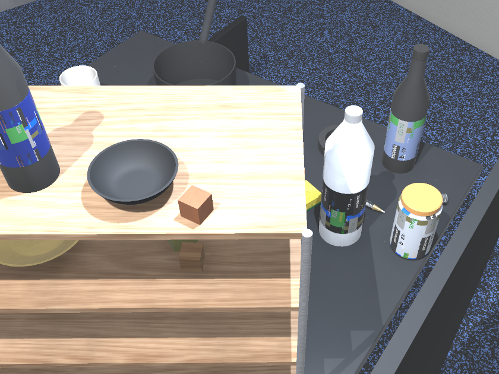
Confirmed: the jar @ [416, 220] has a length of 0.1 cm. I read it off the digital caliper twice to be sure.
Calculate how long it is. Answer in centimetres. I think there's been a mix-up: it looks like 15.4 cm, not 0.1 cm.
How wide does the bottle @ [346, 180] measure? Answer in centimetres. 8.4 cm
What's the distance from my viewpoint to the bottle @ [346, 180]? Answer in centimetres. 104.5 cm
